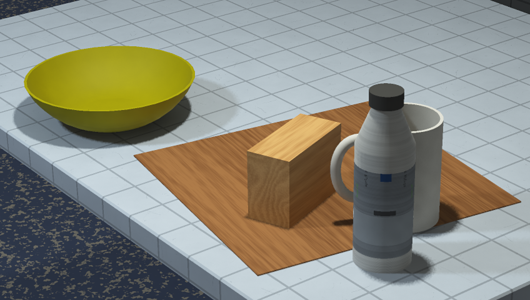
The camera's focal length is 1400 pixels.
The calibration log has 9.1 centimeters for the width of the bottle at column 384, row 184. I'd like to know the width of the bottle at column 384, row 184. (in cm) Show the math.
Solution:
Real size = 9.1 cm, as given
So the width is 9.1 cm.
